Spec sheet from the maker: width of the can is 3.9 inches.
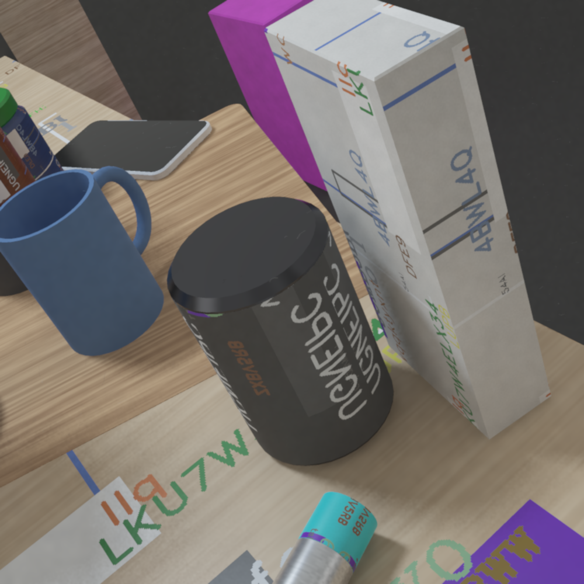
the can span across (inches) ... 3.9
